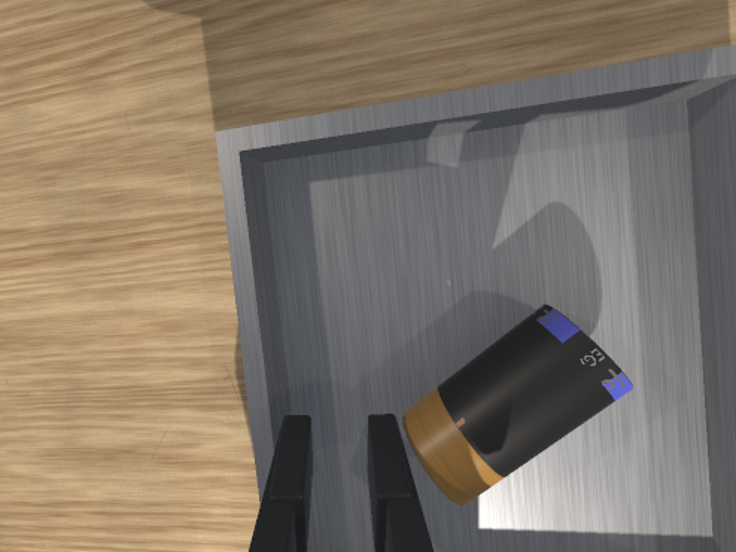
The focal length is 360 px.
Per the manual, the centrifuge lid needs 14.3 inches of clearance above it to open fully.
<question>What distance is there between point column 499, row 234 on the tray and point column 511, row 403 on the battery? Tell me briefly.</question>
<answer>Around 1.8 inches, point to point.</answer>
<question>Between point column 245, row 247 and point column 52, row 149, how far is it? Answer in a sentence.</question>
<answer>The distance is about 3.7 inches.</answer>
